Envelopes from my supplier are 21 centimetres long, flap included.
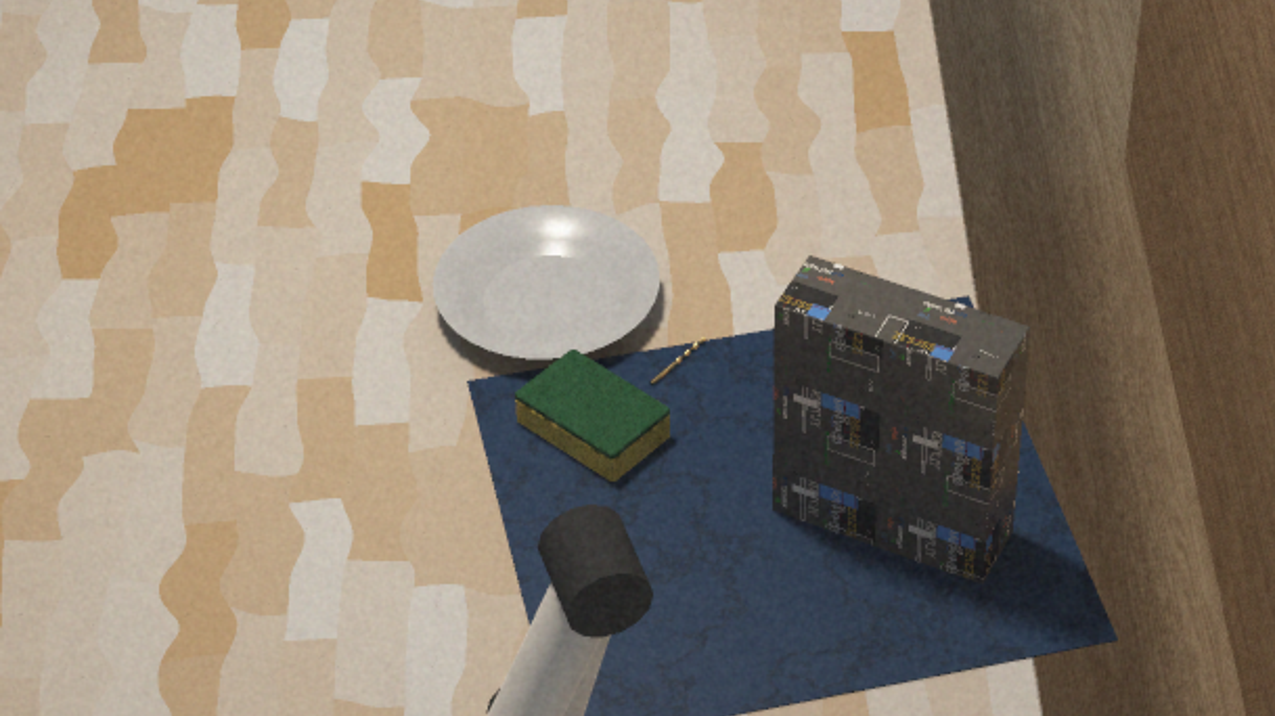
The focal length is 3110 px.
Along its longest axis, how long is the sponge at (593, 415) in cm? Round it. approx. 11 centimetres
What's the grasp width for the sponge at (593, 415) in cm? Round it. approx. 7 centimetres
